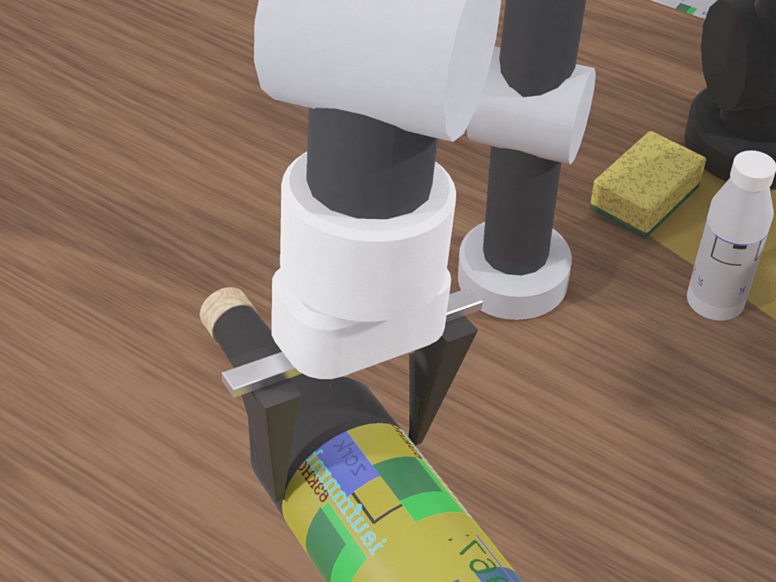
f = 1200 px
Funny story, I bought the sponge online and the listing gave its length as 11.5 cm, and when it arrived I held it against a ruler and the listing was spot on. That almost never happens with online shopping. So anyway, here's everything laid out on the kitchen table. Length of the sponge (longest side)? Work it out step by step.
Actual size ≈ 11.5 cm (your figure)
No estimate is needed, so the answer is 11.5 cm.
